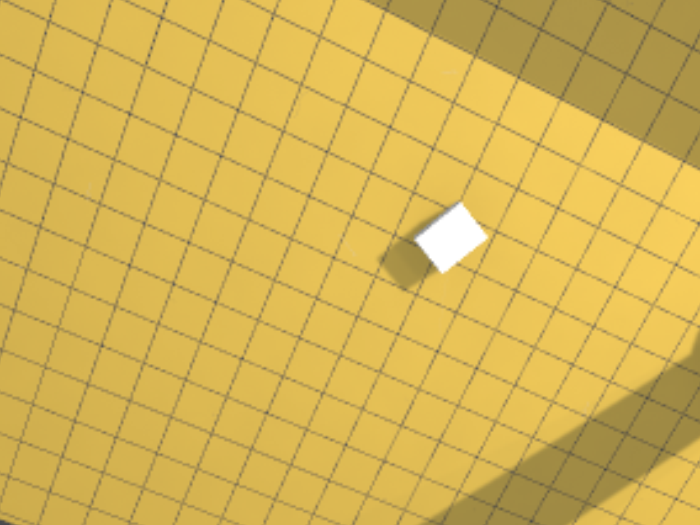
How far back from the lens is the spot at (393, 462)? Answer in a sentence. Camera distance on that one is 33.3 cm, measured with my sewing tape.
Seen from the camera, the spot at (393, 462) lies at a depth of 33.3 cm.

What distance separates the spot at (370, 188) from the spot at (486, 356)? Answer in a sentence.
The spot at (370, 188) and the spot at (486, 356) are 10.5 cm apart.

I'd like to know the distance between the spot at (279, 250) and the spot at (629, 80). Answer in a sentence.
The direct distance between the spot at (279, 250) and the spot at (629, 80) works out to 18.8 cm.

